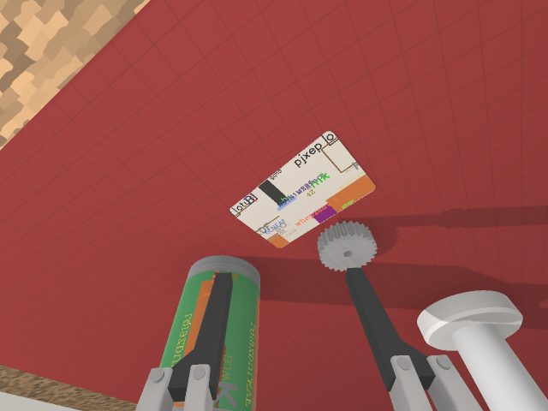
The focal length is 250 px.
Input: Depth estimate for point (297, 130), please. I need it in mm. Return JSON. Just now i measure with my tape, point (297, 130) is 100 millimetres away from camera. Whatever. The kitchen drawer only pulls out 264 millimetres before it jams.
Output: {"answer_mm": 100}
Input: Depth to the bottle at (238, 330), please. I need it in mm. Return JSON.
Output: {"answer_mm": 117}
